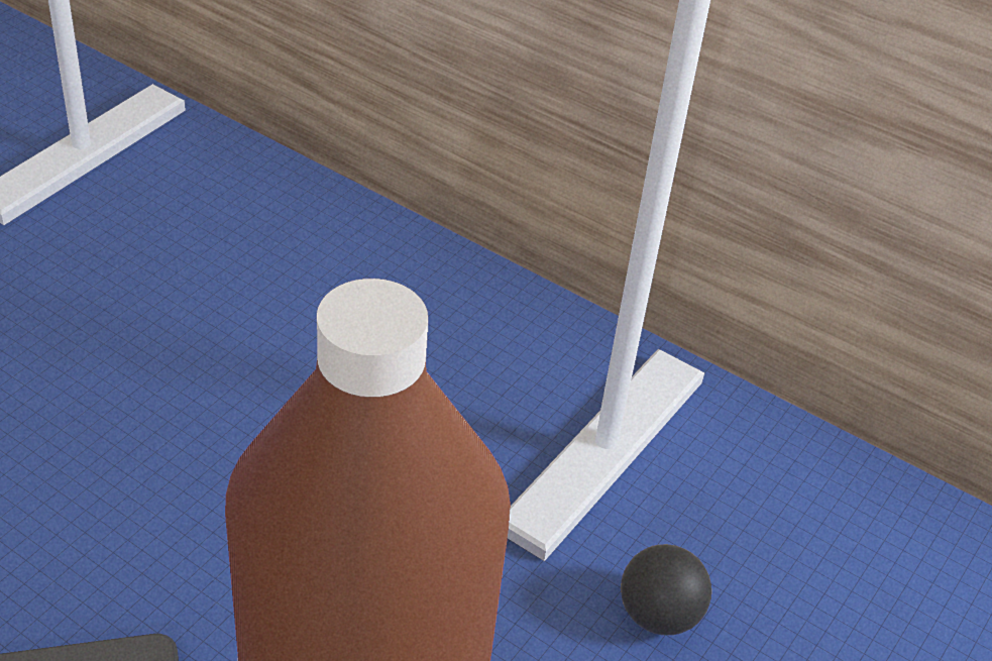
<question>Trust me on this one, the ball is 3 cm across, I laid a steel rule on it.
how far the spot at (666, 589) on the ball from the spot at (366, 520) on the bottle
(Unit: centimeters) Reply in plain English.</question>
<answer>Straight line: 21 cm.</answer>
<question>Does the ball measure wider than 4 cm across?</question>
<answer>no</answer>
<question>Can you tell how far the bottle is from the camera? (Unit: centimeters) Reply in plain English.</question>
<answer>That's 29 cm.</answer>
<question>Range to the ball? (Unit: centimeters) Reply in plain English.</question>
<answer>47 cm.</answer>
